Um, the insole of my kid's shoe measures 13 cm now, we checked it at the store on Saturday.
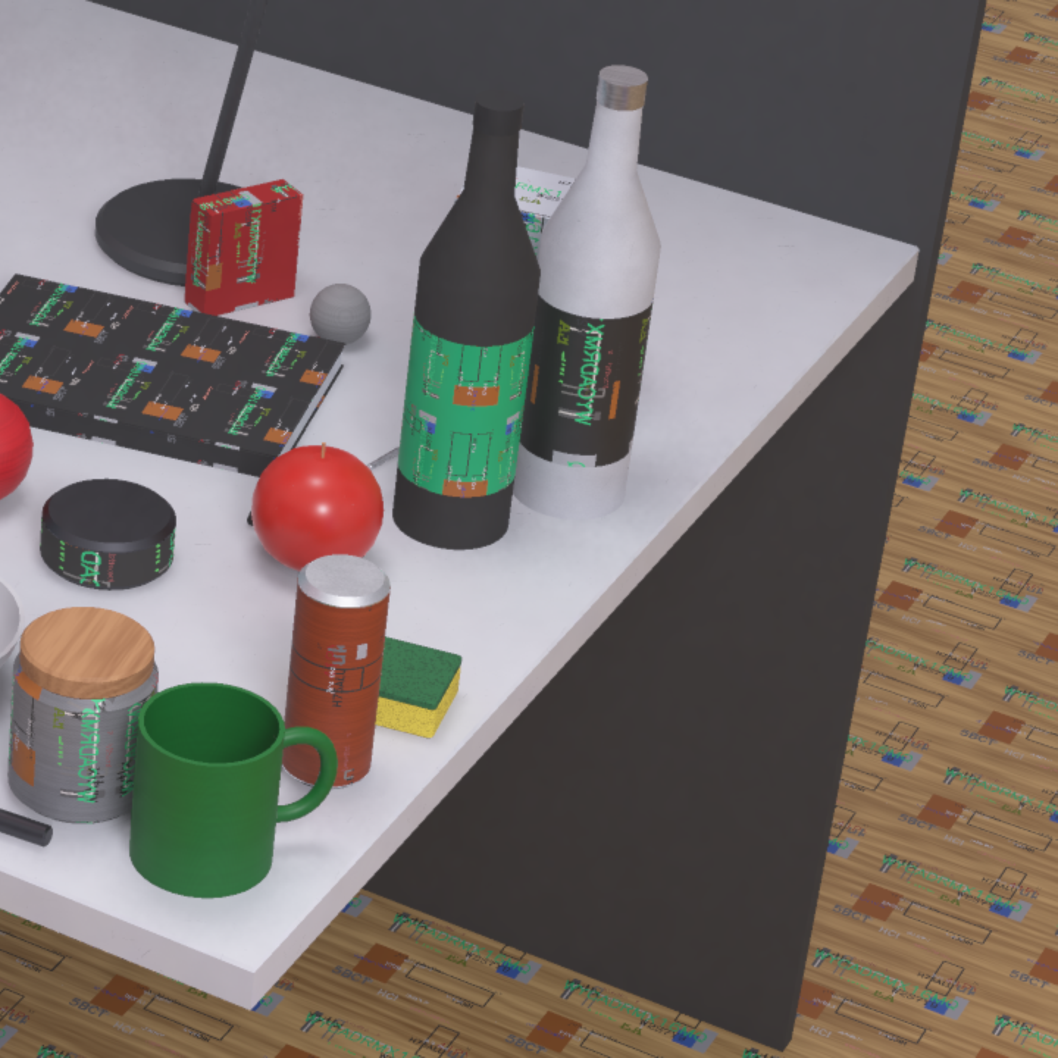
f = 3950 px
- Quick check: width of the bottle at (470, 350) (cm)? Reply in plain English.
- I'd estimate 7 centimeters.
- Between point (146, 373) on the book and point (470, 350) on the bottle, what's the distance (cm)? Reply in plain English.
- roughly 29 centimeters
